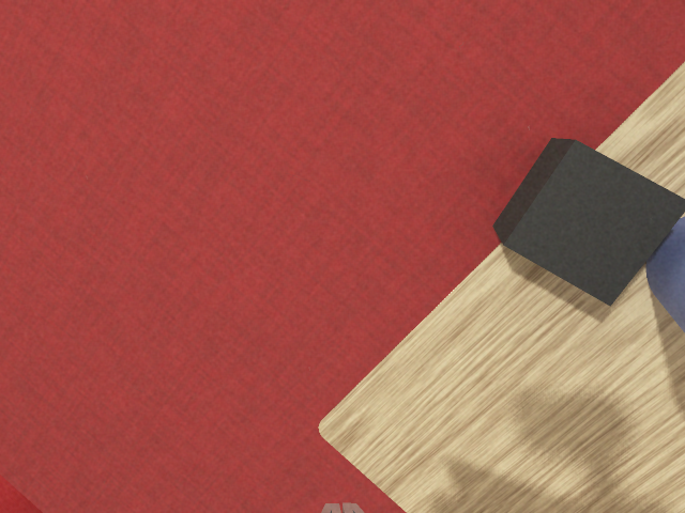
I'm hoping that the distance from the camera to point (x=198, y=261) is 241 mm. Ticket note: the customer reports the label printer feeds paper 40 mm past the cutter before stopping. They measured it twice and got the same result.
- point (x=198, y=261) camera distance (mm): 325
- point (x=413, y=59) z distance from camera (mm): 282
